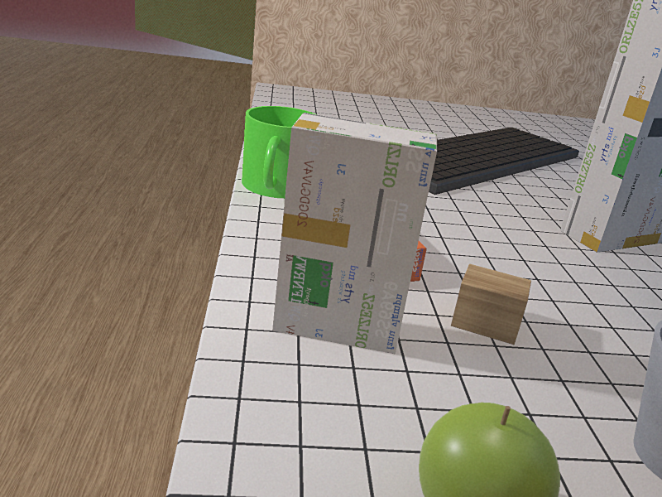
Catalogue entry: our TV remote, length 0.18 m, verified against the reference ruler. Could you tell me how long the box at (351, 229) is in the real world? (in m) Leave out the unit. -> 0.158
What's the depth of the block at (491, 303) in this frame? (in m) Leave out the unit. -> 0.474
